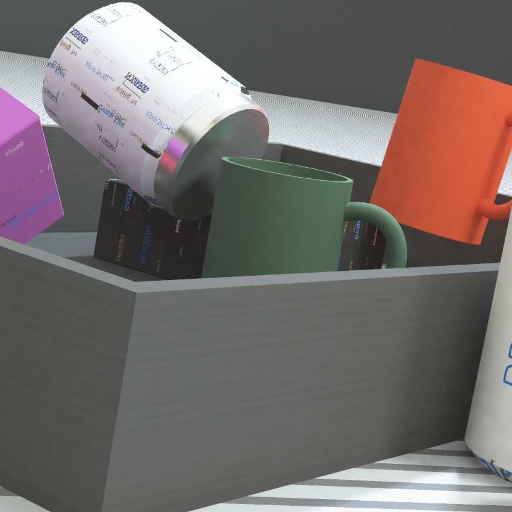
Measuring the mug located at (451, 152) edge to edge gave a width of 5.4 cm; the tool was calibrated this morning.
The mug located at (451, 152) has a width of 5.4 cm.
